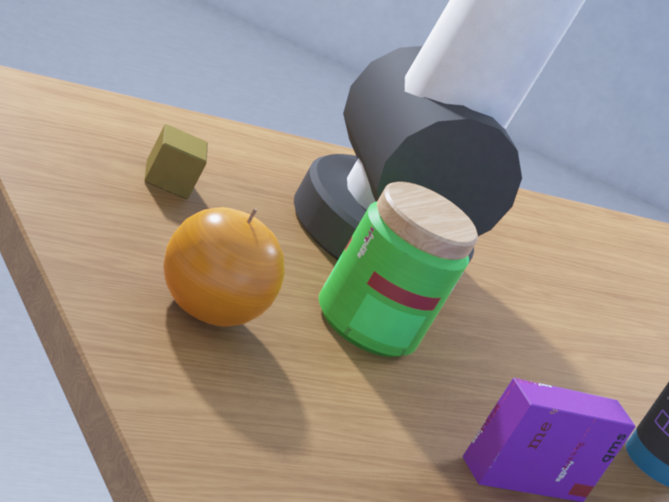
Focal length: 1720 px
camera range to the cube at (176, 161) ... 121.1 centimetres.
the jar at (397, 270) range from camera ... 113.2 centimetres.
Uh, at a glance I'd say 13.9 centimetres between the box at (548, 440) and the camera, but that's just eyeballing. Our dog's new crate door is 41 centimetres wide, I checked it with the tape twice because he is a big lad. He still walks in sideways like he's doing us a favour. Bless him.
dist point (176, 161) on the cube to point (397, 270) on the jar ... 18.8 centimetres.
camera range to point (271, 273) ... 106.9 centimetres.
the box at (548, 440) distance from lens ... 108.5 centimetres.
